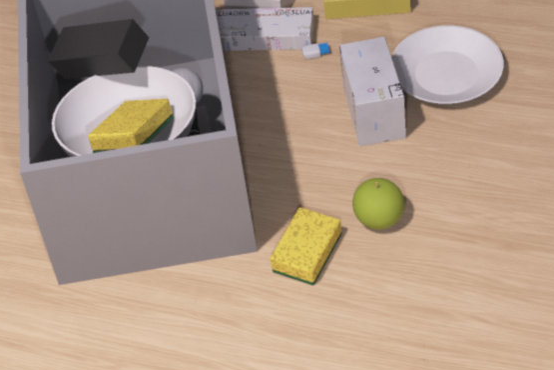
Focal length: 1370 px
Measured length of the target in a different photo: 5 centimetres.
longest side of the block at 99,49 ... 13 centimetres
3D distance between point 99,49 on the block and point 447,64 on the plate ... 51 centimetres
